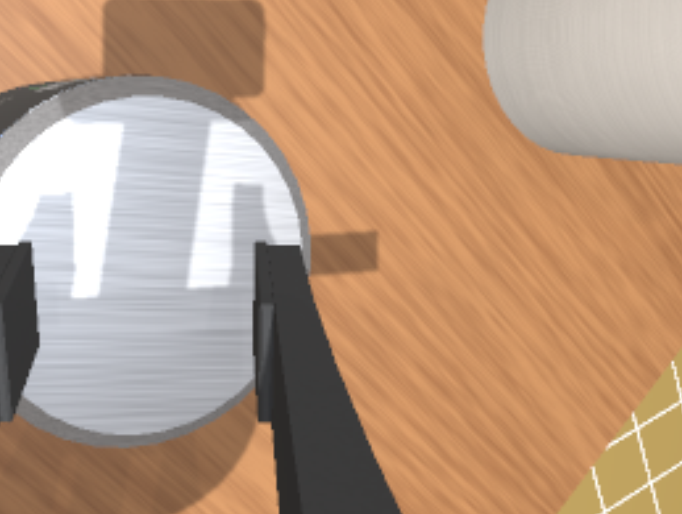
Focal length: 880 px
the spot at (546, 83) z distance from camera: 308 mm
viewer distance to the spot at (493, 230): 344 mm
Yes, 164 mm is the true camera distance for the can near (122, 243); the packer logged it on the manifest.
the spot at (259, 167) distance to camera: 175 mm
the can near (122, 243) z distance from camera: 164 mm
